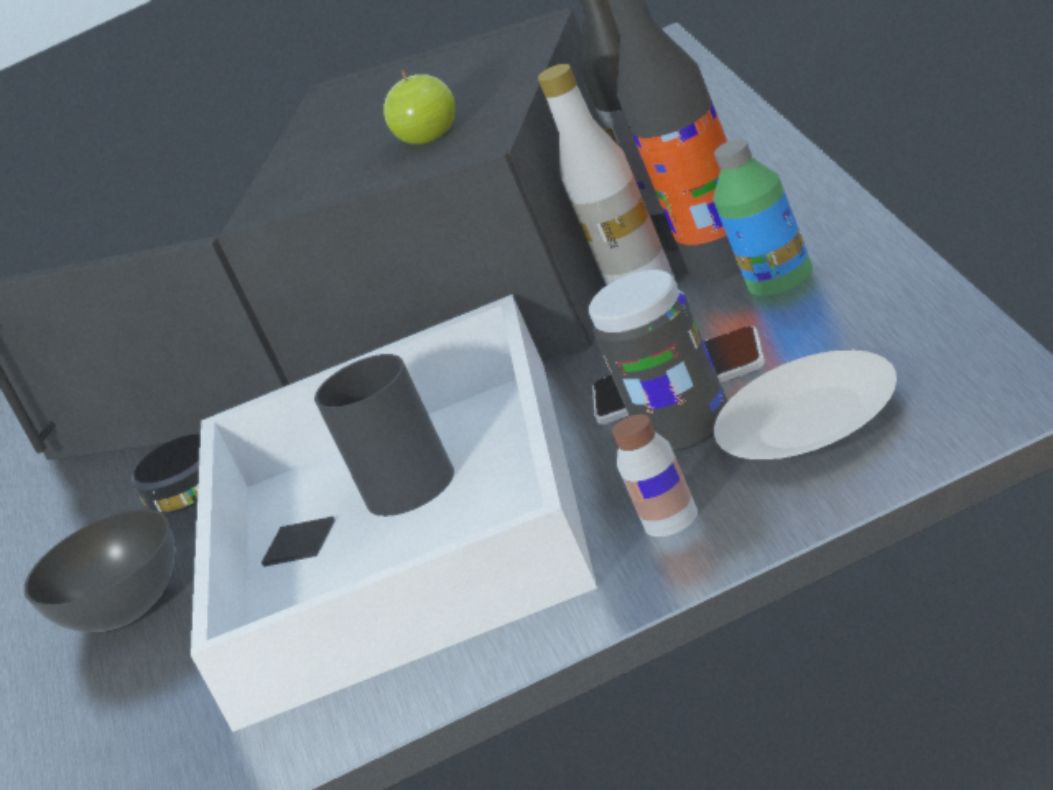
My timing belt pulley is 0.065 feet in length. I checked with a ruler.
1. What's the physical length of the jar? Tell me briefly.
It measures roughly 0.5 feet.
